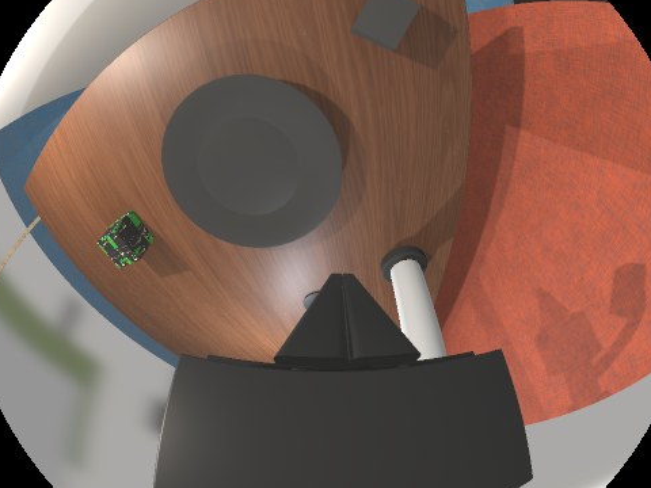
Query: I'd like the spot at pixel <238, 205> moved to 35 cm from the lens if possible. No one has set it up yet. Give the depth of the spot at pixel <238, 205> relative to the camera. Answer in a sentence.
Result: The z-distance from the camera to the spot at pixel <238, 205> is 33.6 cm.
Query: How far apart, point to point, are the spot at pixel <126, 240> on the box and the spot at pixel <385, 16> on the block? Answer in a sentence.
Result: The segment joining the spot at pixel <126, 240> on the box and the spot at pixel <385, 16> on the block has a length of 51.6 cm.
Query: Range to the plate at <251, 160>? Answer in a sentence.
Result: The camera is separated from the plate at <251, 160> by 28.7 cm.
